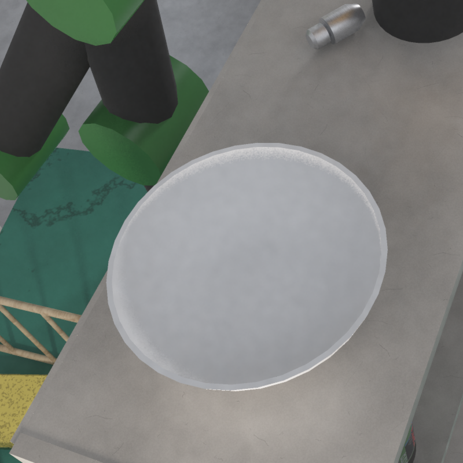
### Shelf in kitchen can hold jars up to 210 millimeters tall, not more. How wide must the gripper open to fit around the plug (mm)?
19 millimeters

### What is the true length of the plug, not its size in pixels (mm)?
43 millimeters

